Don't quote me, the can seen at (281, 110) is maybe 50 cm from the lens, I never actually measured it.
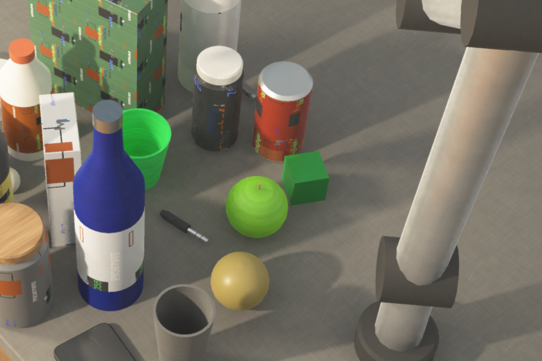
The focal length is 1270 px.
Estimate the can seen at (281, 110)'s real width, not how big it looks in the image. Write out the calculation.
Depth ≈ 156.0 cm
Edge pixels: (255, 108), (307, 114)
Size in pixels = √((307 - 255)² + (114 - 108)²) = 52 px
Physical size = depth × size in pixels / focal length = 156.0 × 52 / 1270 = 6.4 cm
